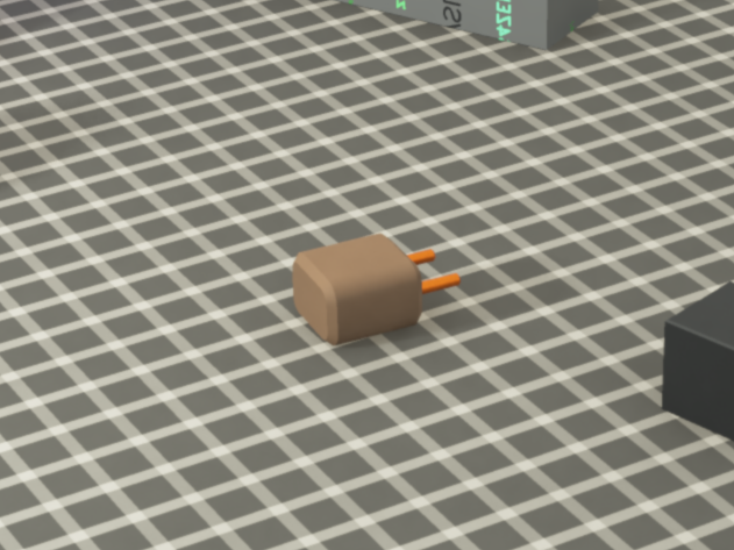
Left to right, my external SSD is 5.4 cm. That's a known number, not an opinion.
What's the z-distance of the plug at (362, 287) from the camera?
88.7 cm
